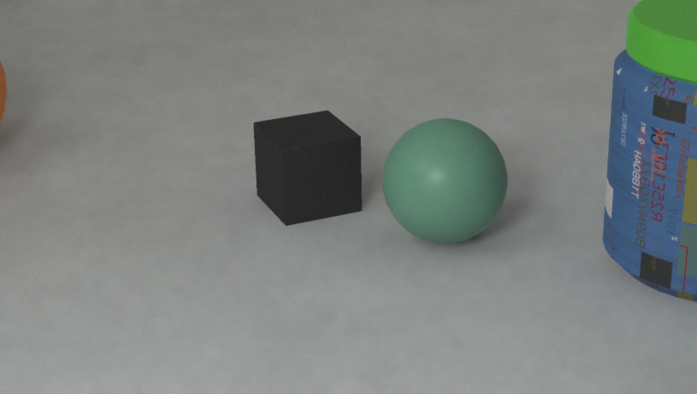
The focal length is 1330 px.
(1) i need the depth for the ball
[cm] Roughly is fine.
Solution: About 50 centimetres
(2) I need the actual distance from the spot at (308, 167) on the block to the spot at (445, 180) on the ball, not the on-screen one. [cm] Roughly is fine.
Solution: About 7 centimetres
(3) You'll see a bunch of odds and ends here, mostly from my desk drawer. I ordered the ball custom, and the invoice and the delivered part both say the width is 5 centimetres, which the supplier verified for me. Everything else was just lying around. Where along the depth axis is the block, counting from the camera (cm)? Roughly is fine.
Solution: About 56 centimetres
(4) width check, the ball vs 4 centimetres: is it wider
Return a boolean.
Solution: True
